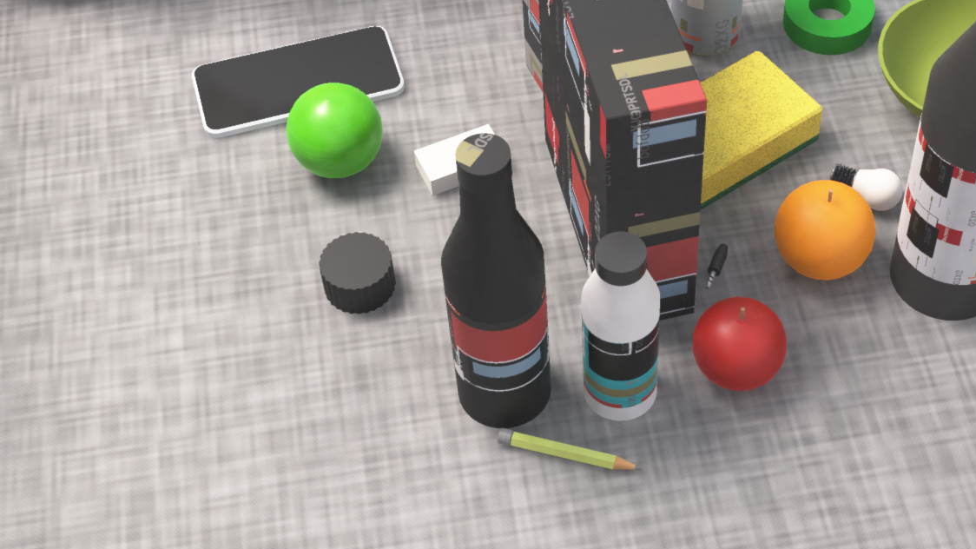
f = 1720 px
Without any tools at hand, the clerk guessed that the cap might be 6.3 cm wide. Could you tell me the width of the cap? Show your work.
Depth ≈ 112.9 cm
Opposite edges: (322, 279), (392, 267)
Size in pixels = √((392 - 322)² + (279 - 267)²) = 71 px
Actual size = depth × size in pixels / focal length = 112.9 × 71 / 1720 = 4.7 cm
